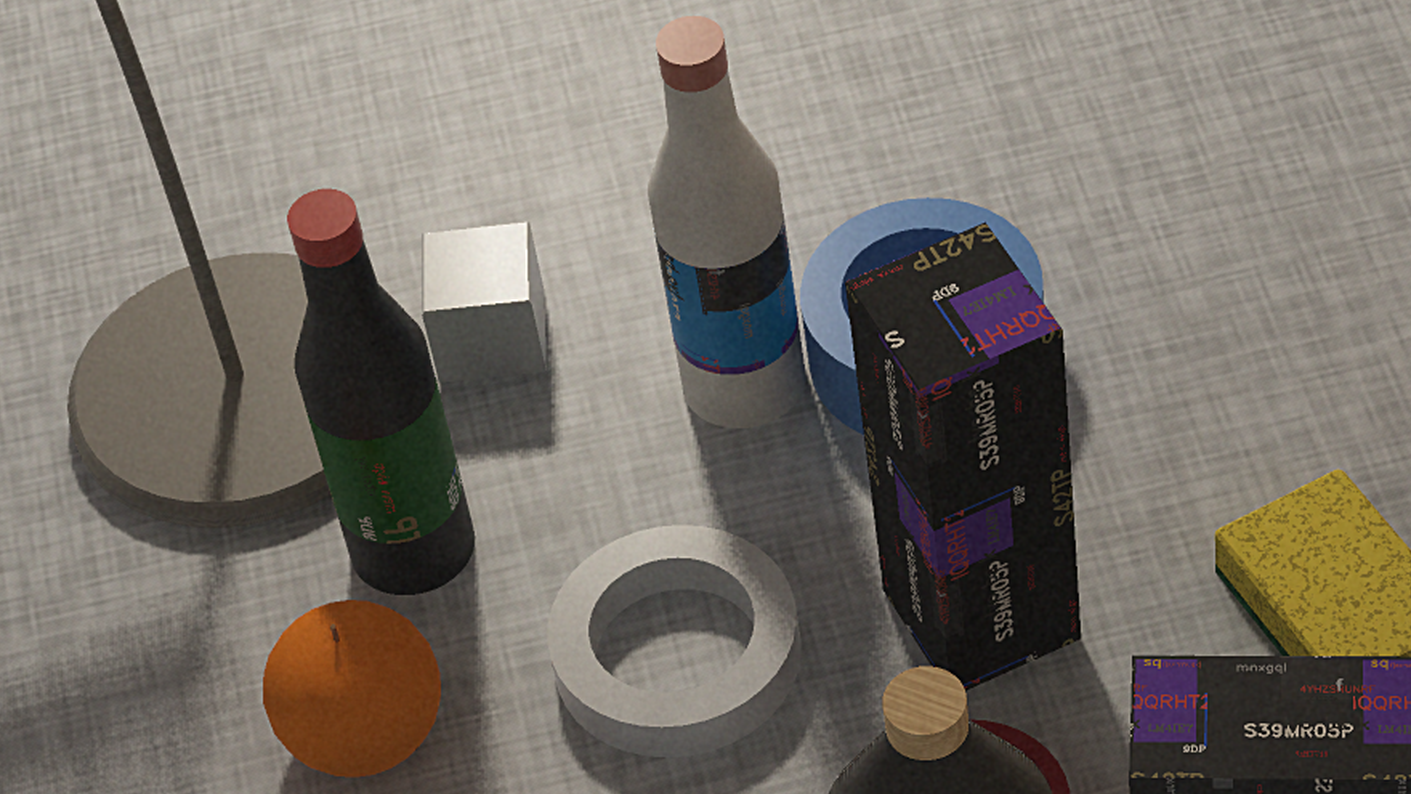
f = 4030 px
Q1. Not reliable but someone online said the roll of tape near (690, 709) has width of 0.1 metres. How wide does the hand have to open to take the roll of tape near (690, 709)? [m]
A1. Somewhere near 0.11 metres.

